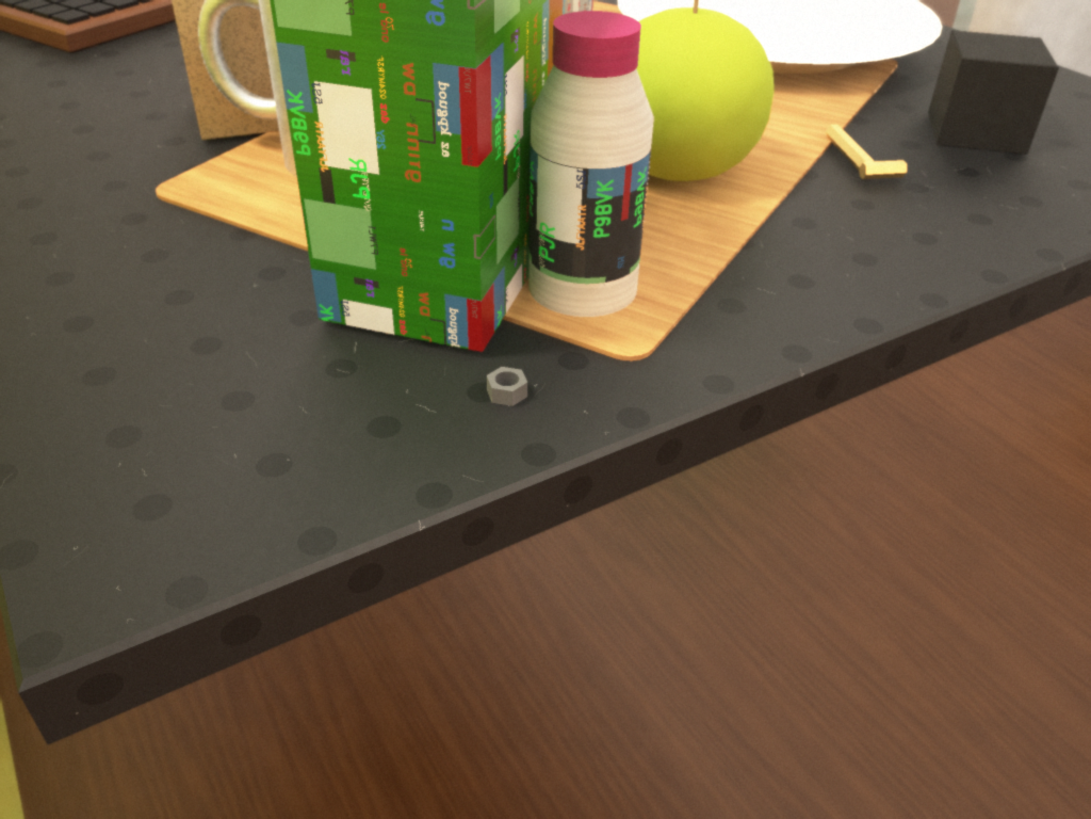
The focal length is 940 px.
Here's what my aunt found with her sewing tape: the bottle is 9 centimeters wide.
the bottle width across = 9 centimeters
